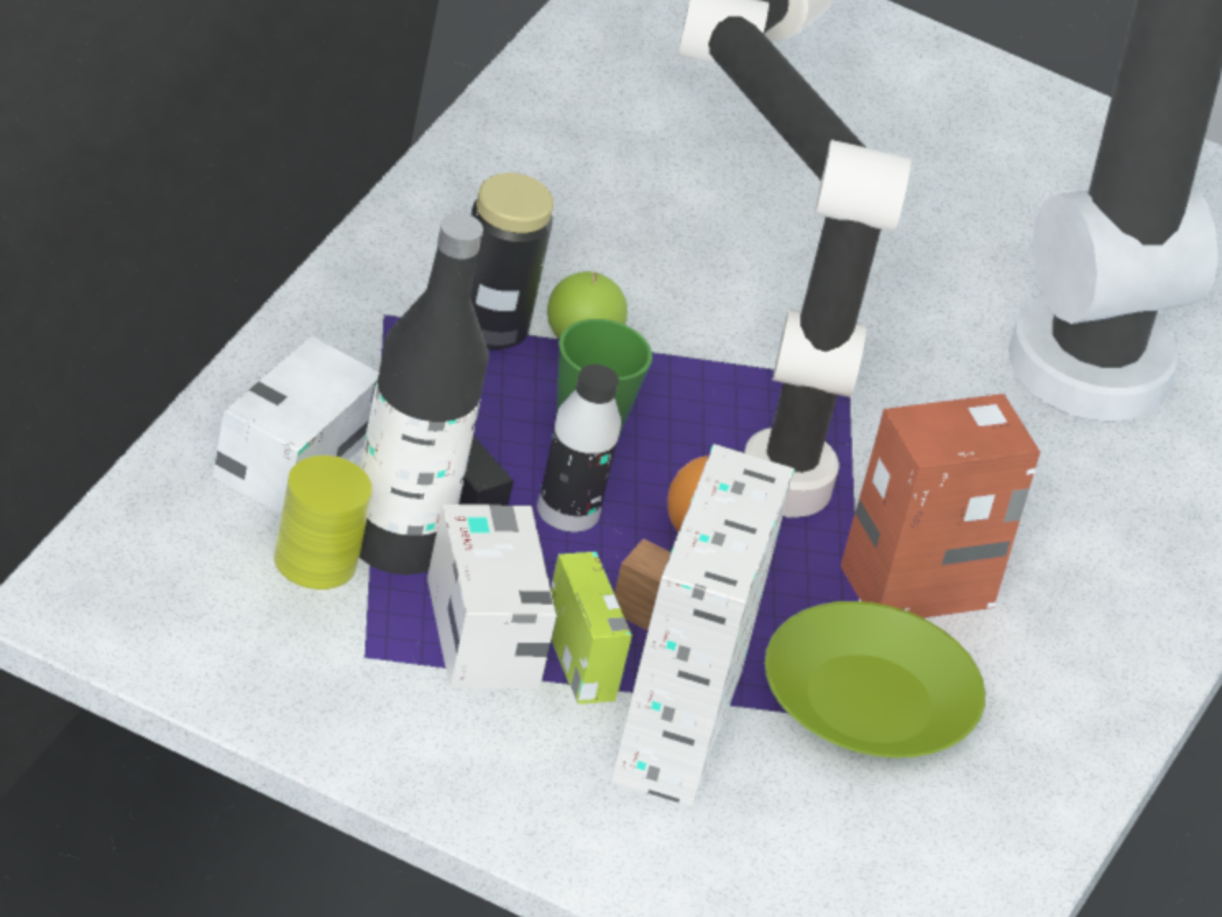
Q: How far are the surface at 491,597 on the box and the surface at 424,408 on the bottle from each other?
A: Just about 0.14 m.
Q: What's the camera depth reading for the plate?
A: Estimated at 4.17 m.
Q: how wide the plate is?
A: Approximately 0.16 m.
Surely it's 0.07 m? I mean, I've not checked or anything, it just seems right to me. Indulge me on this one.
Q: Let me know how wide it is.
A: Something like 0.16 m.
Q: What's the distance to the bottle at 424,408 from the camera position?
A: 4.05 m, roughly.
